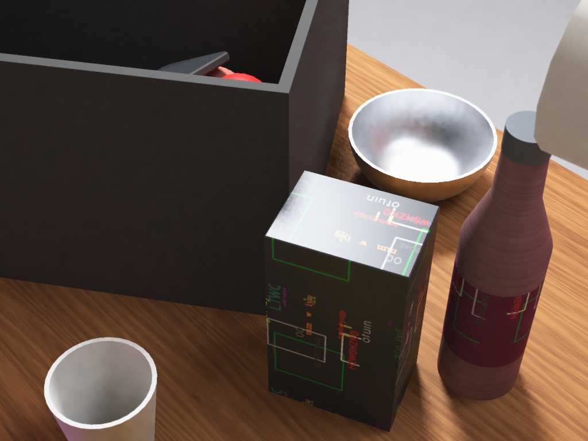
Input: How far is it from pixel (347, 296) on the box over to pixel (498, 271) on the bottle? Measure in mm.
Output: Roughly 97 mm
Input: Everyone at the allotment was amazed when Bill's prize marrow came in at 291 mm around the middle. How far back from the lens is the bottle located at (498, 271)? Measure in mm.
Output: Roughly 593 mm
